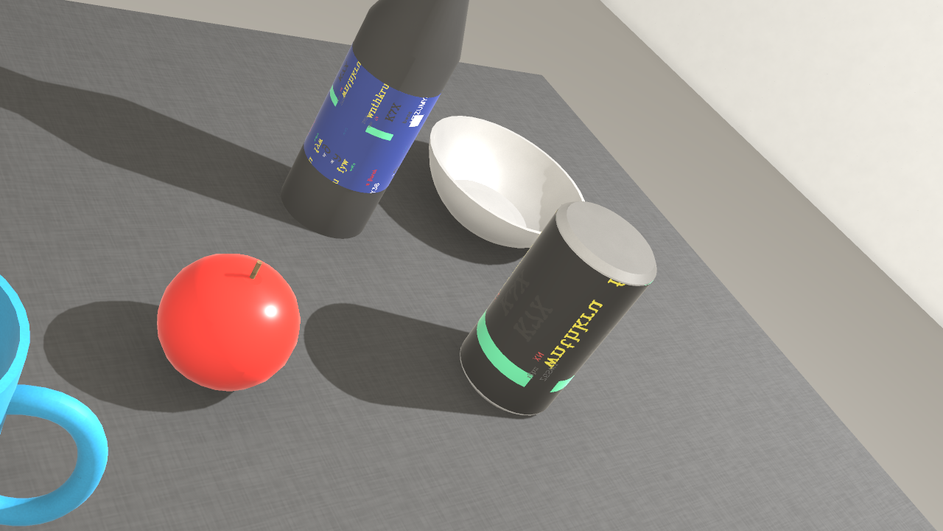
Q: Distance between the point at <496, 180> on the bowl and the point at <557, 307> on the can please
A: about 25.2 cm
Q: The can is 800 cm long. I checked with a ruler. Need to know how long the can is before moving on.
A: It looks closer to 13.2 cm, so I'd double-check that 800 cm.
